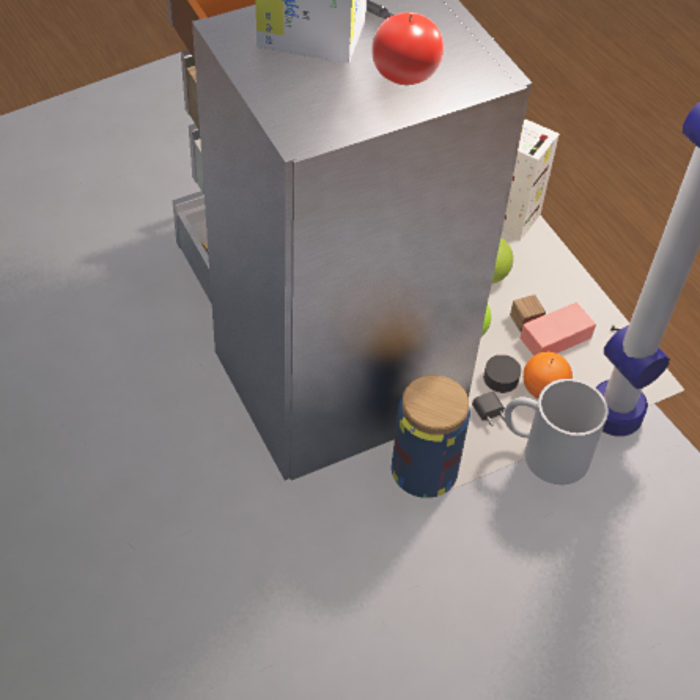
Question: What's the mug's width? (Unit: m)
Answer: about 0.11 m

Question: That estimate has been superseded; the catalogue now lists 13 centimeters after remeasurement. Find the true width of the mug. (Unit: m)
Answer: 0.13 m

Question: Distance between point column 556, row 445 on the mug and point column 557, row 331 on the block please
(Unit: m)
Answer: about 0.26 m

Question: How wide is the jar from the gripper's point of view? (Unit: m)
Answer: about 0.1 m

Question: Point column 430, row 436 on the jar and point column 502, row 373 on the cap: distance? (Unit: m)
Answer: about 0.28 m

